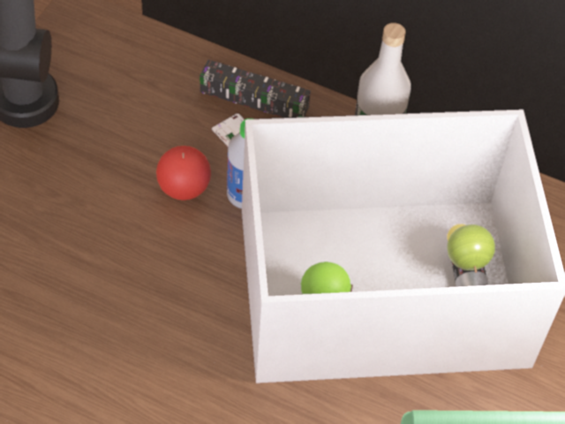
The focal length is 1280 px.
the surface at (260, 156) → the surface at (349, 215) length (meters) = 0.2
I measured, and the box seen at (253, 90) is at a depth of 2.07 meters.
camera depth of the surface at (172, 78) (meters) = 2.13
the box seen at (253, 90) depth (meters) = 2.07
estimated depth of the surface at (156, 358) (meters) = 1.83
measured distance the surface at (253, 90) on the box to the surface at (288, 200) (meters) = 0.22
